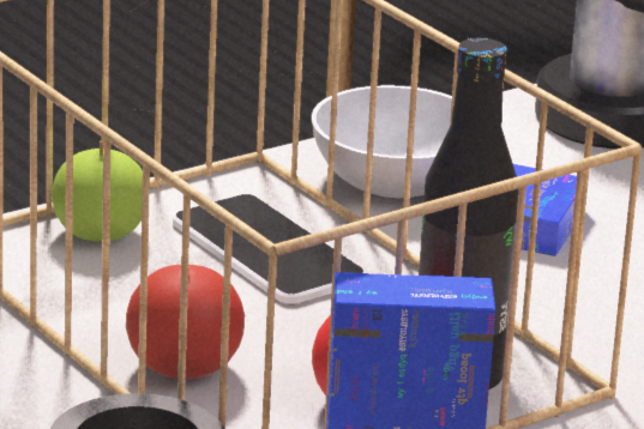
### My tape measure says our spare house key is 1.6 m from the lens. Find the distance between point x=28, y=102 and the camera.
4.41 m.

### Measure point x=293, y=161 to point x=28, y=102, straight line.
2.4 m.

